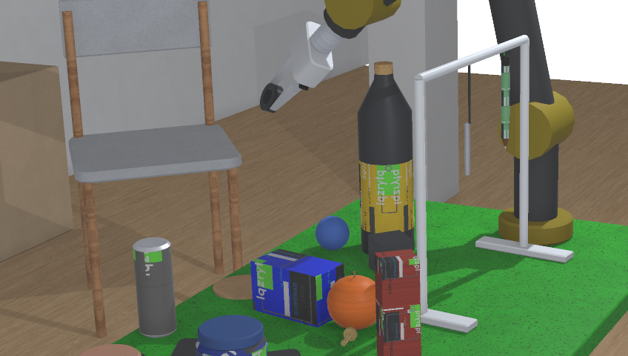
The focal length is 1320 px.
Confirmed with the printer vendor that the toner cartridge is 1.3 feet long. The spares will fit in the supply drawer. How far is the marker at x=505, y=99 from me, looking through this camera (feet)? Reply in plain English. Roughly 6.5 feet.
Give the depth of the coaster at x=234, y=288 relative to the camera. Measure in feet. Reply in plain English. 6.6 feet, roughly.
